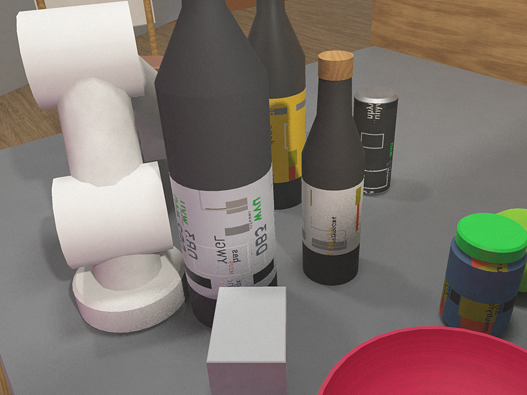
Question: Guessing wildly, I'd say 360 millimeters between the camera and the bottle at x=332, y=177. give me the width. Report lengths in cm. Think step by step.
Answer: Distance ~ 47.5 cm
Endpoints: (301, 168), (364, 168)
Span in pixels = 364 - 301 = 63 px
Focal length ~ 510 px
Physical span = distance * span in pixels / focal length = 47.5 * 63 / 510 = 5.9 cm
